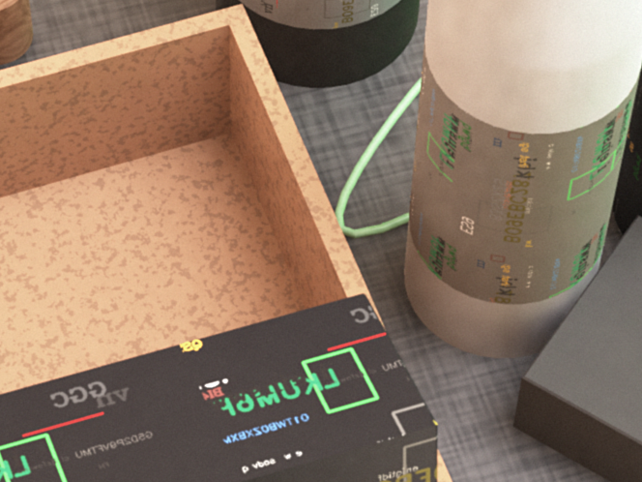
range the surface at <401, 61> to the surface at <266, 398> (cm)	33.3
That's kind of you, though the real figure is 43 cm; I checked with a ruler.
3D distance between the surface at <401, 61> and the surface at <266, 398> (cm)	43
